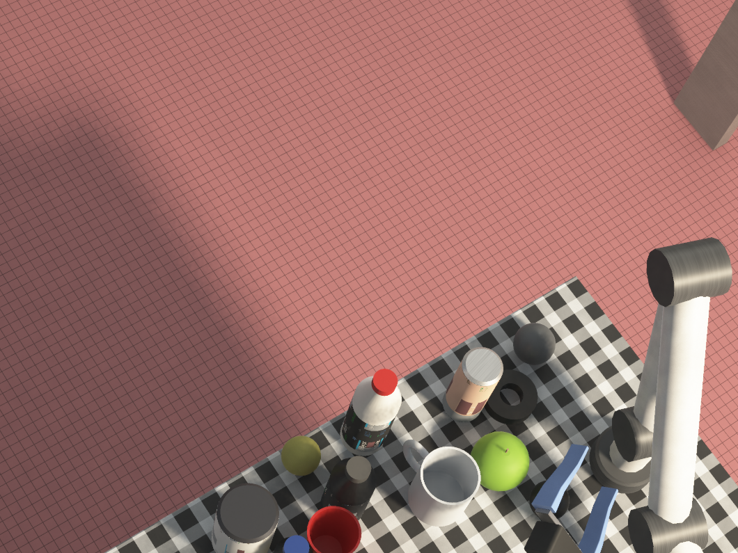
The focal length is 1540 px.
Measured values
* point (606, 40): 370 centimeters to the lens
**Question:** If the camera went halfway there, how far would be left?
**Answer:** 185 centimeters.

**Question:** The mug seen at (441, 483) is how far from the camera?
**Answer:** About 212 centimeters.

